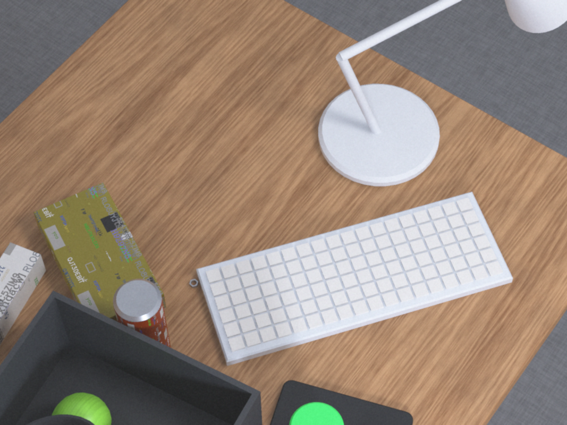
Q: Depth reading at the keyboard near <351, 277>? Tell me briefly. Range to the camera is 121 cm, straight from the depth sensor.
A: I'll go with the given 121 cm.
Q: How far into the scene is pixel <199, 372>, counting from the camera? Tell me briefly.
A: The camera is 108 cm from pixel <199, 372>.
